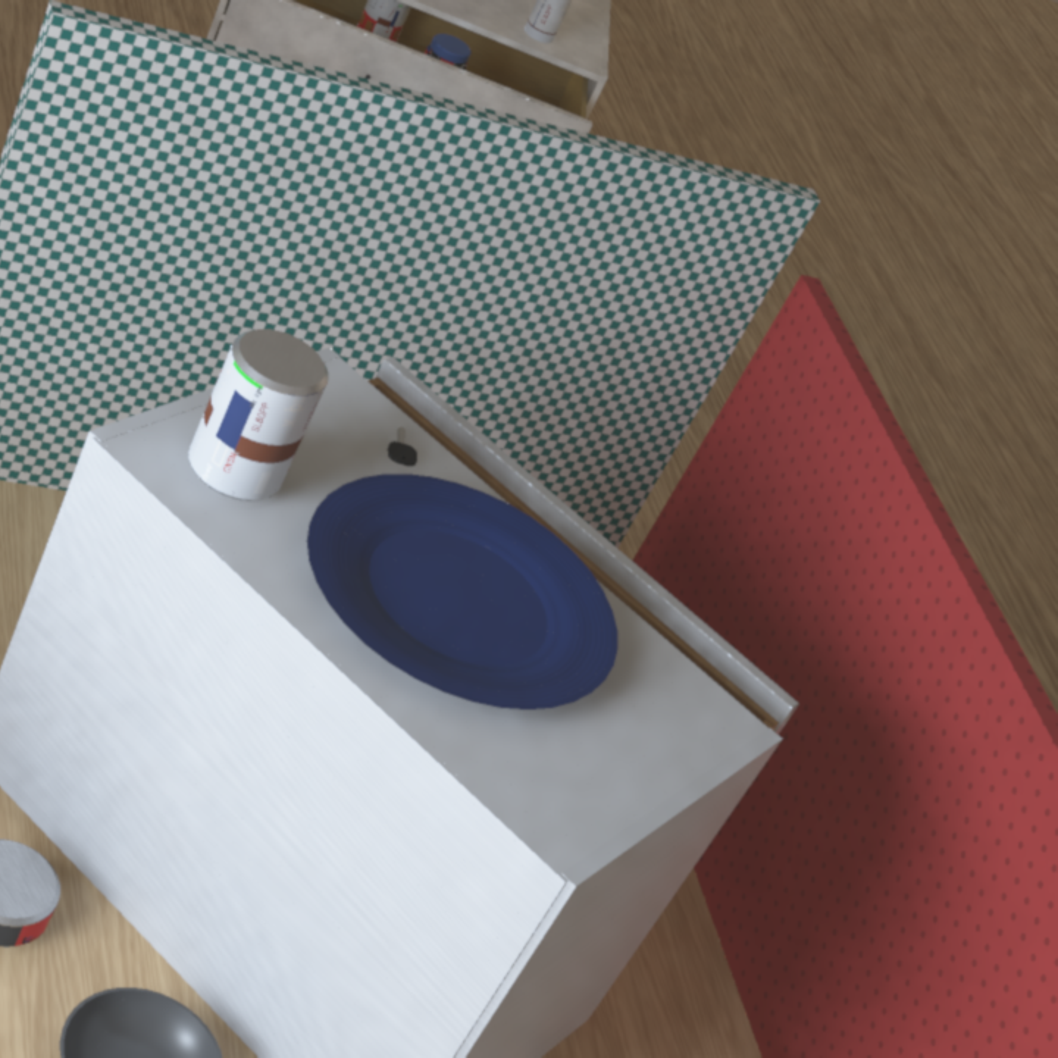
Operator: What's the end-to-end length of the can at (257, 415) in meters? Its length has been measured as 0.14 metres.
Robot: 0.14 metres.
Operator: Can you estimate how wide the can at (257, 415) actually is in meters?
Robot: 0.08 metres wide.
